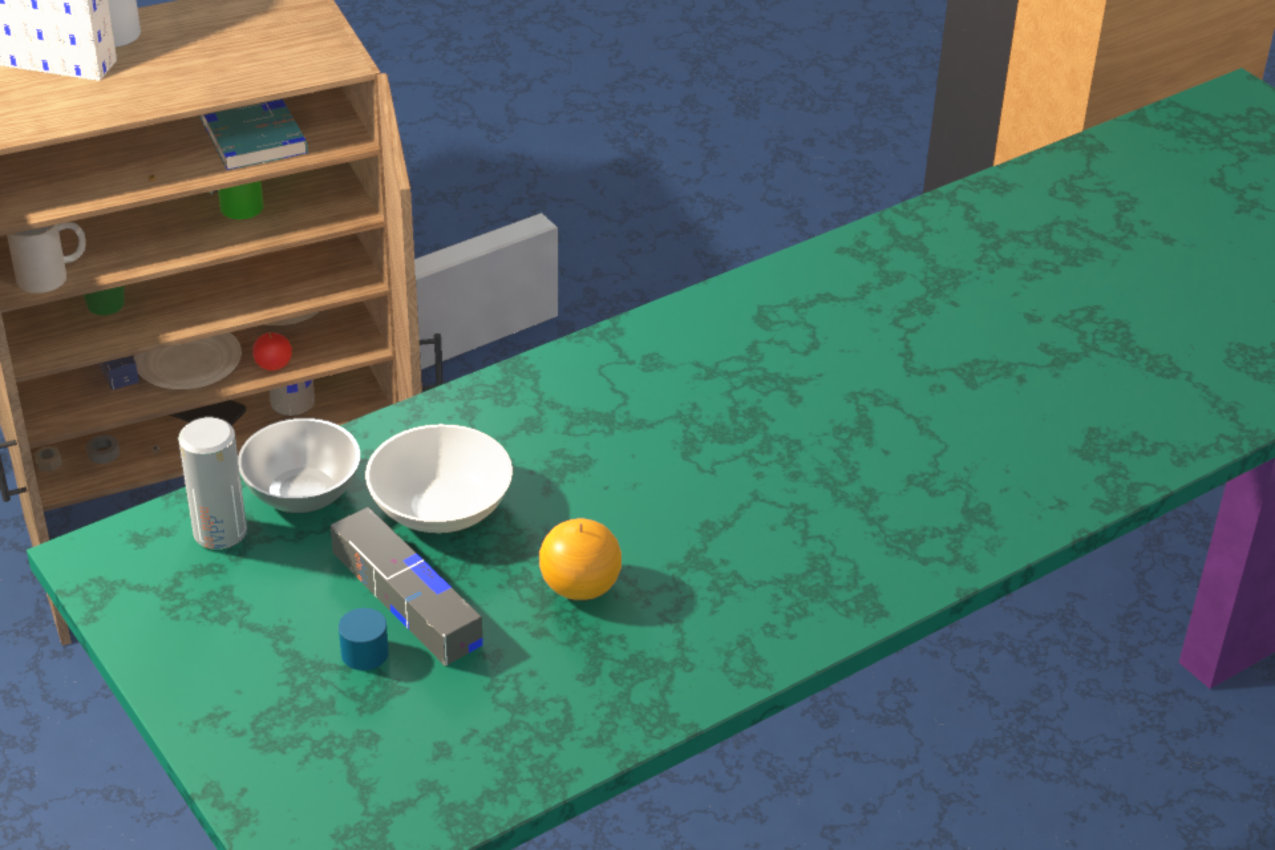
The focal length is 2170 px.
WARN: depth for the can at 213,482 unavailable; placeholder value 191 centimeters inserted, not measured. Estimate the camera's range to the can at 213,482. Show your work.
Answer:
Real span ≈ 5.1 cm
Edges: (187, 487), (239, 480)
Apparent span = √((239 - 187)² + (487 - 480)²) = 52 px
Distance = focal length × real span / apparent span = 2170 × 5.1 / 52 = 212.8 cm
